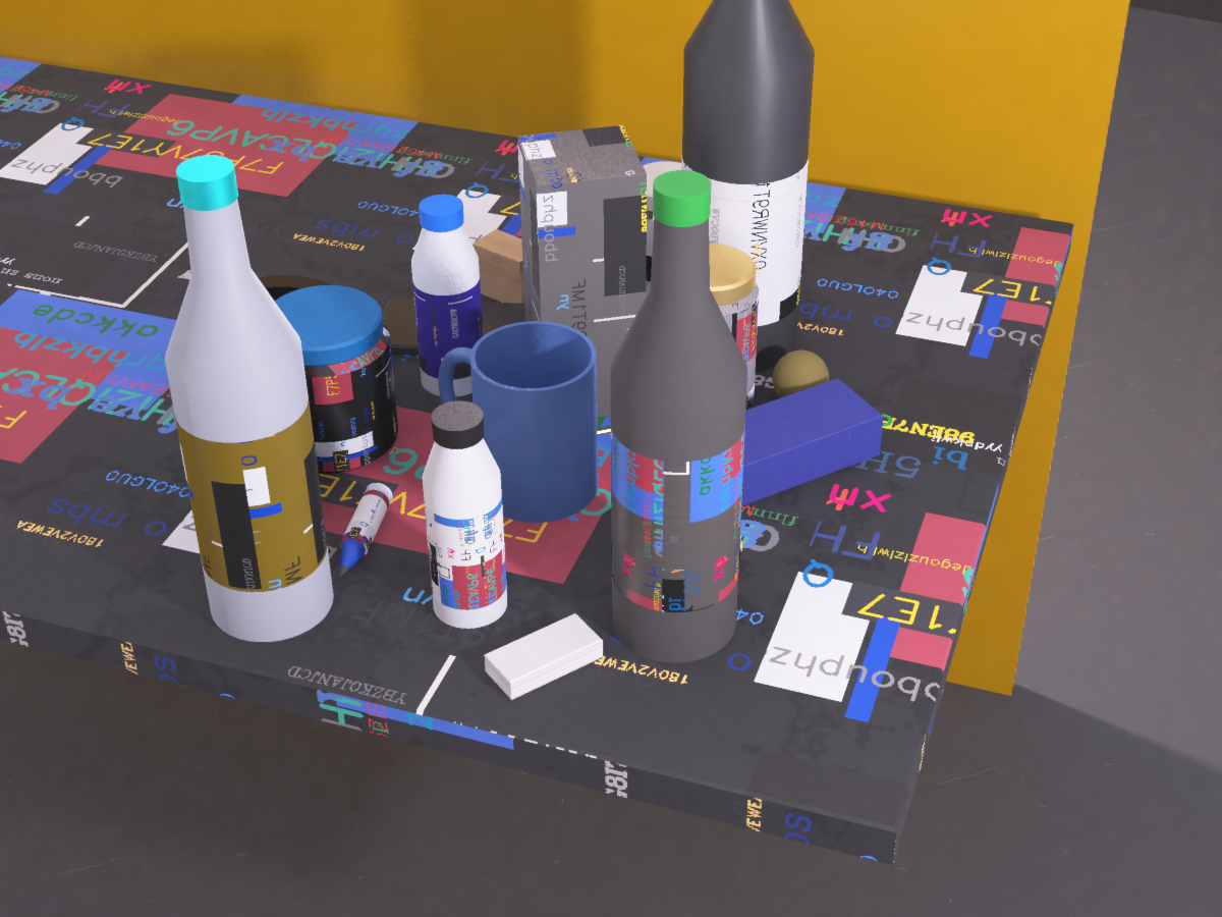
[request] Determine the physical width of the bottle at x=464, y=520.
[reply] ~4.5 centimeters
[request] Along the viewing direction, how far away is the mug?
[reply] ~116.1 centimeters
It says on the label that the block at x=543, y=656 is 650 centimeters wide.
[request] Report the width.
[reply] That 650 centimeters doesn't fit this picture. I'd estimate 3.2 centimeters.
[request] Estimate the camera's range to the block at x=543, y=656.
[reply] ~108.5 centimeters
